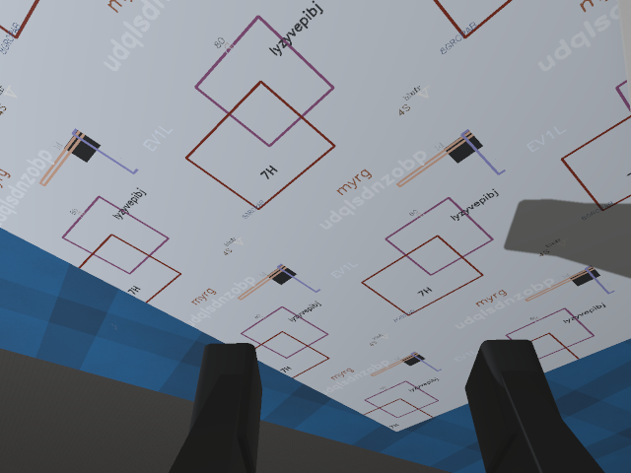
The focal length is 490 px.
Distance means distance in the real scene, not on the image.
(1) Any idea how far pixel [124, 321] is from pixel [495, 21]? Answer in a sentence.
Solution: Measured point to point, pixel [124, 321] and pixel [495, 21] are 0.17 meters apart.
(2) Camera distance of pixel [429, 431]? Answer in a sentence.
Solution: The range from the camera to pixel [429, 431] is 0.265 meters.
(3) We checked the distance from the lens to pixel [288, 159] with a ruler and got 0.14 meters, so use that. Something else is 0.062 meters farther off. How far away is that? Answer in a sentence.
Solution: It works out to 0.202 meters.
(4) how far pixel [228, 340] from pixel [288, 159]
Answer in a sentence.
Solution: In the real scene, pixel [228, 340] and pixel [288, 159] are separated by 0.094 meters, point to point.
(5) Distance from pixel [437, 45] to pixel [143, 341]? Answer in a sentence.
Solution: The straight-line distance between pixel [143, 341] and pixel [437, 45] is 0.159 meters.
